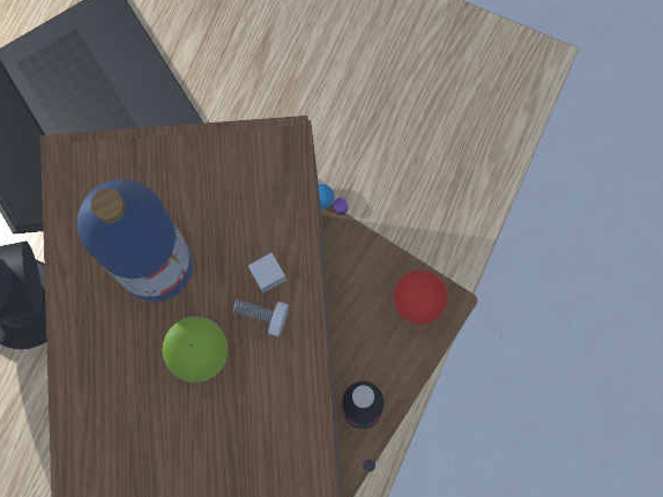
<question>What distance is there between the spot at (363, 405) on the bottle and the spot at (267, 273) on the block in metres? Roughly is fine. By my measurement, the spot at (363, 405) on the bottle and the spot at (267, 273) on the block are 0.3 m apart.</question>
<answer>0.3 m</answer>
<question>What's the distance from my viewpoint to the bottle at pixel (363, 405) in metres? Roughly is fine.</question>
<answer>1.5 m</answer>
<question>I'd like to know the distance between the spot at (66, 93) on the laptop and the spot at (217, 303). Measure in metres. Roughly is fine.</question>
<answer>0.6 m</answer>
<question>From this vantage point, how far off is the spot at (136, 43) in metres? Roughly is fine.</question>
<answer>1.7 m</answer>
